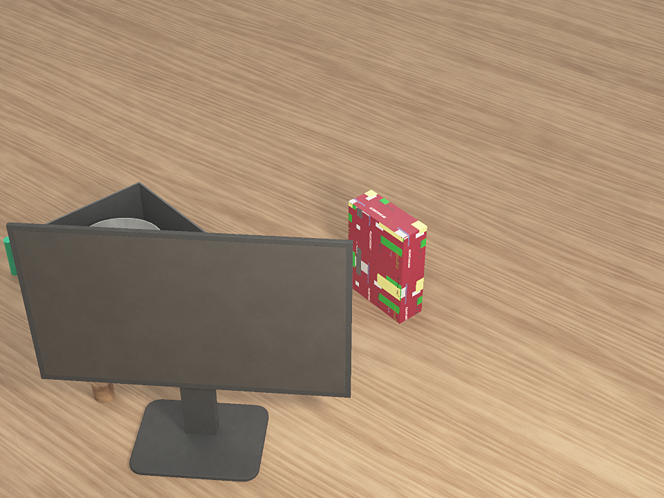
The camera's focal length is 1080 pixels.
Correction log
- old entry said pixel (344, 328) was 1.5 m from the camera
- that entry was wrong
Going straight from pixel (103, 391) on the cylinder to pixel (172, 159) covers 0.8 m.
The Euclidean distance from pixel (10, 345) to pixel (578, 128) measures 1.45 m.
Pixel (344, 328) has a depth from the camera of 1.67 m.
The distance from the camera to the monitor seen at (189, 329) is 1.7 m.
